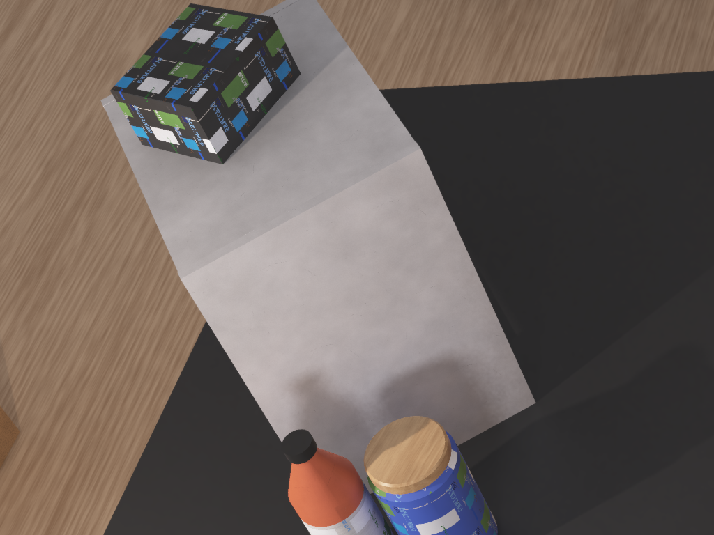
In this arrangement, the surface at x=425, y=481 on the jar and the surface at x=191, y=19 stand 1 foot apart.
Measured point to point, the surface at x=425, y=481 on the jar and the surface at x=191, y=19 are 1 foot apart.
